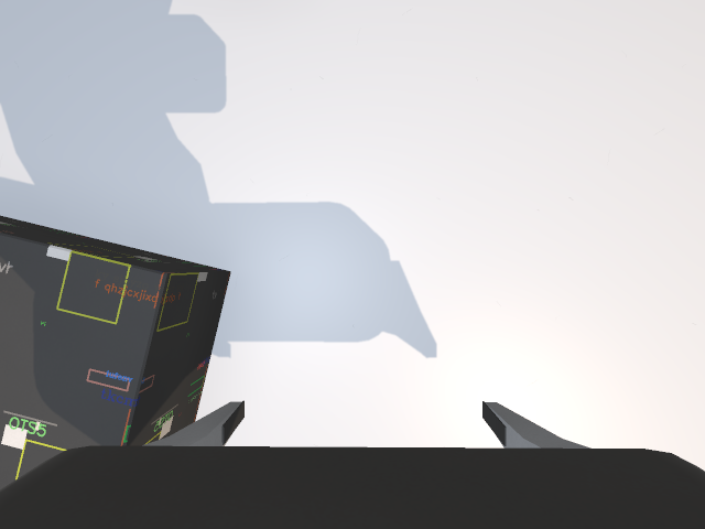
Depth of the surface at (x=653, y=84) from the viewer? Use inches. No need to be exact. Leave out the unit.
8
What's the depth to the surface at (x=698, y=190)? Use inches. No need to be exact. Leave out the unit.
8
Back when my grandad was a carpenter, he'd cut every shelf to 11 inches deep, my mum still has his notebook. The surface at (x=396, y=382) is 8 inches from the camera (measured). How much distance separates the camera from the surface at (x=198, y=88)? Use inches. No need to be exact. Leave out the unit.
8
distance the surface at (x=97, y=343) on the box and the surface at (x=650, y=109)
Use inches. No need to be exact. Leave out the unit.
12
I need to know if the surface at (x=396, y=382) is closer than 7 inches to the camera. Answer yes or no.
no
